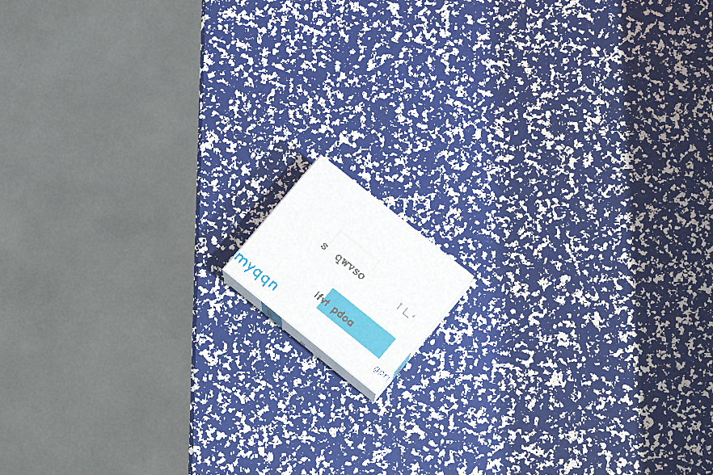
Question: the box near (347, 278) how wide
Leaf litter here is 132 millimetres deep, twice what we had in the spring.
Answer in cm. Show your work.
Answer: Distance from the camera ≈ 82.5 cm
Edge pixels: (270, 214), (424, 340)
Apparent span = √((424 − 270)² + (340 − 214)²) = 199 px
Focal length ≈ 1860 px
Physical span = distance from the camera × apparent span / focal length = 82.5 × 199 / 1860 = 8.8 cm
